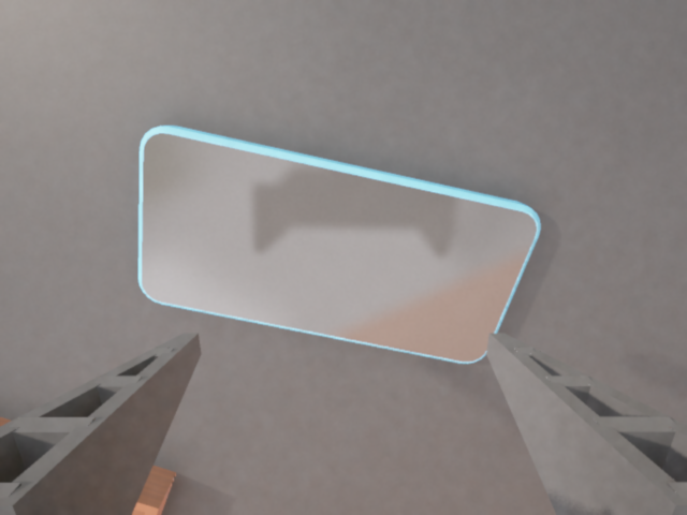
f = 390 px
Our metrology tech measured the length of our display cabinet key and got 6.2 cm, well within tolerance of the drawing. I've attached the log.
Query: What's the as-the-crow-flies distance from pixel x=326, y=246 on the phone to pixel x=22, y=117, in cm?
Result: 11.6 cm
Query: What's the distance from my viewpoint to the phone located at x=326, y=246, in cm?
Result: 14.1 cm
